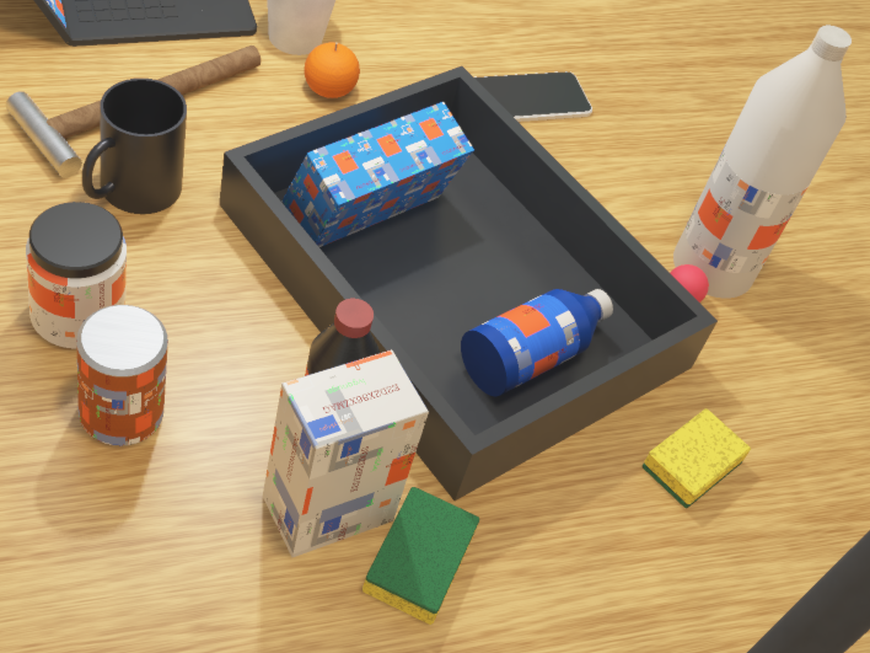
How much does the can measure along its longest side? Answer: 124mm.
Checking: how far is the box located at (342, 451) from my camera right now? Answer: 997mm.
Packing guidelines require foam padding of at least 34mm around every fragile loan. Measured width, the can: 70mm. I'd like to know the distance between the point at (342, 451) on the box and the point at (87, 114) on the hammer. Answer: 546mm.
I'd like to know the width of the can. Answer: 70mm.
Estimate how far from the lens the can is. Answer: 1058mm.
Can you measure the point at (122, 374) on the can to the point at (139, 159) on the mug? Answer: 276mm.
